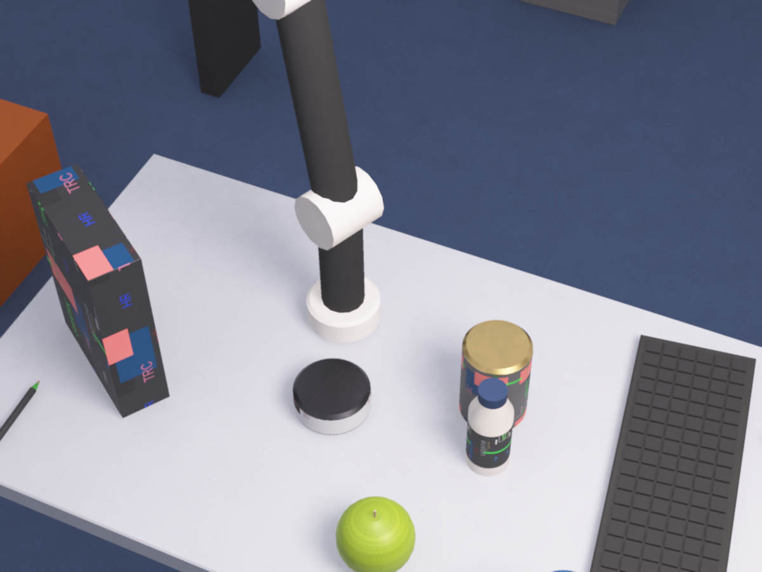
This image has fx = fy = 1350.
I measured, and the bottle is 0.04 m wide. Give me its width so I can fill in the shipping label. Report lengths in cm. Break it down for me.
Physical size = 4.0 cm (given)
So the width is 4.0 cm.
